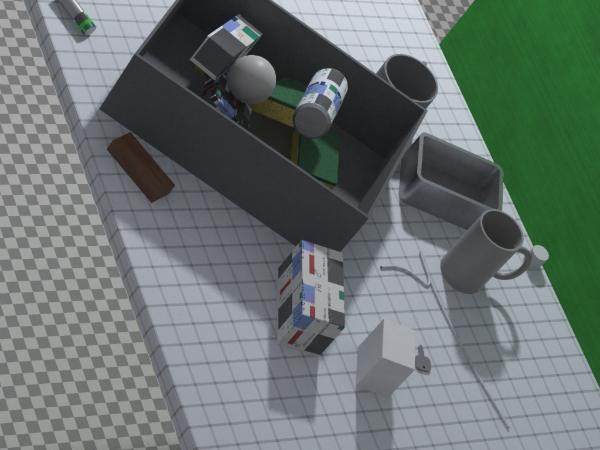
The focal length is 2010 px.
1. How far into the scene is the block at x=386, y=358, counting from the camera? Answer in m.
Looks like 2.62 m.
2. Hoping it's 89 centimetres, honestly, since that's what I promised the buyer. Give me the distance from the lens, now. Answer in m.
Close to 2.62 m.
